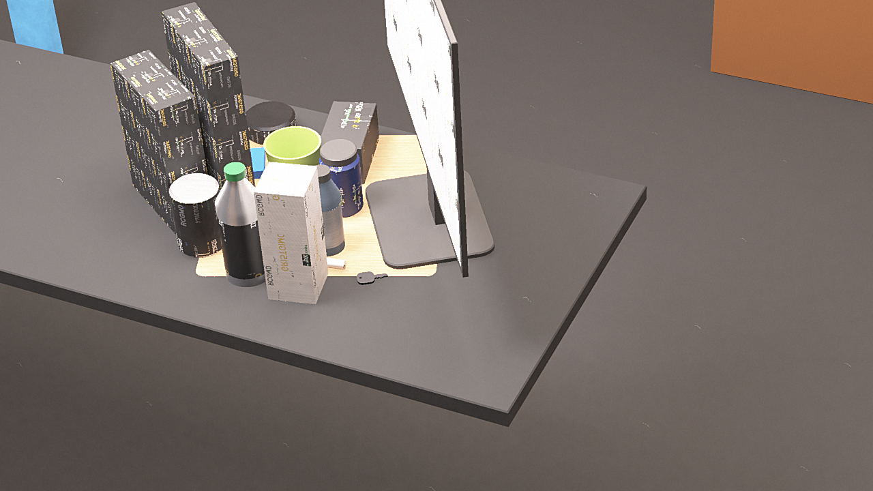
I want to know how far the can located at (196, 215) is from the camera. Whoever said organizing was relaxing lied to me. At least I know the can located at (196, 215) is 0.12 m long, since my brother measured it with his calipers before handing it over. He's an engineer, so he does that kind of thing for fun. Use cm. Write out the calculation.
Real span = 12.0 cm (as stated)
Opposite edges: (193, 173), (196, 257)
Apparent span = sqrt((196 - 193)**2 + (257 - 173)**2) = 84 px
Focal length ~ 1830 px
Distance = focal length * real span / apparent span = 1830 * 12.0 / 84 = 261.4 cm
